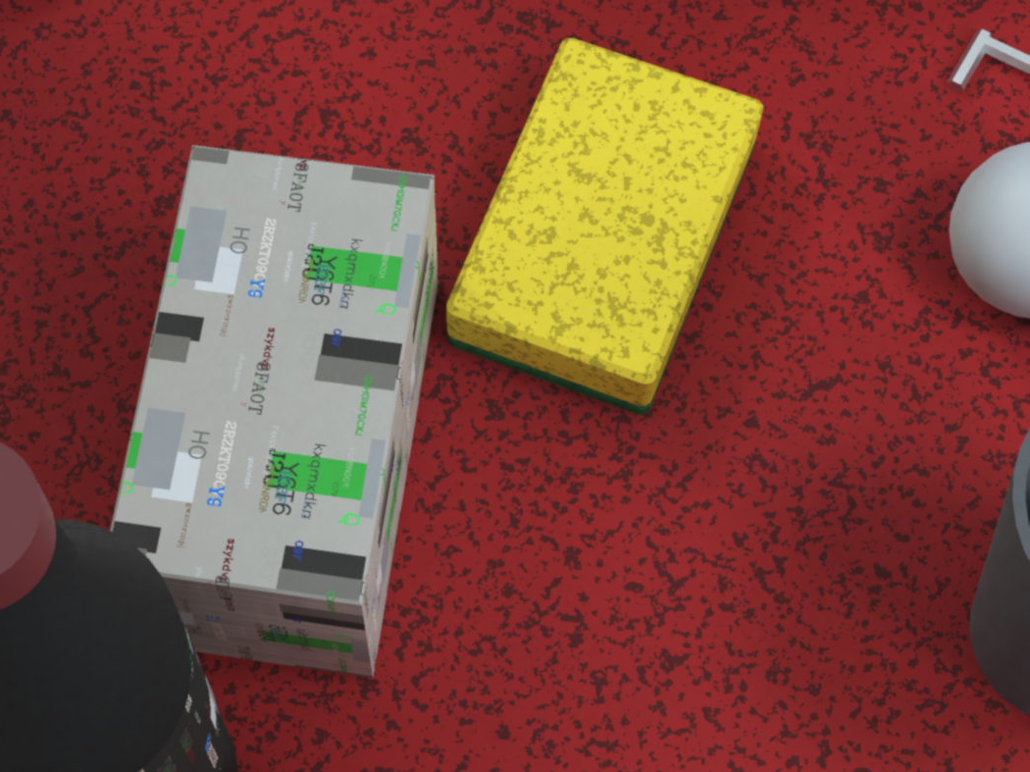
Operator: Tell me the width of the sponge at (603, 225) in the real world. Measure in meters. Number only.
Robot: 0.065
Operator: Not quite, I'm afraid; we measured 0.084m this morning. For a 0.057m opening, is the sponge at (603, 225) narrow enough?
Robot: no
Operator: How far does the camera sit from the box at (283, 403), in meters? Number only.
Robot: 0.782
